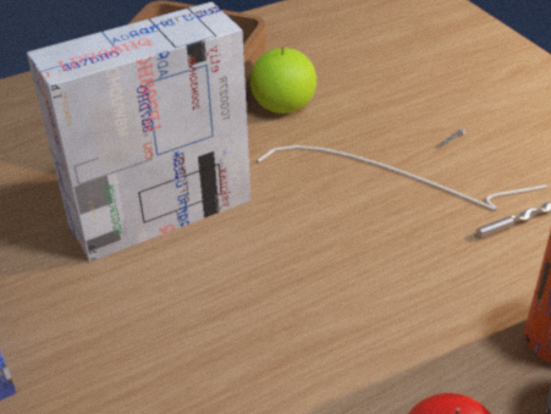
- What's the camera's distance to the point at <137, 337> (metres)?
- 0.755 m.
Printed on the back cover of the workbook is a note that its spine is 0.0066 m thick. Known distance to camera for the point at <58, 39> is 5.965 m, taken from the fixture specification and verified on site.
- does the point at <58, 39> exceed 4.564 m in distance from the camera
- Yes.
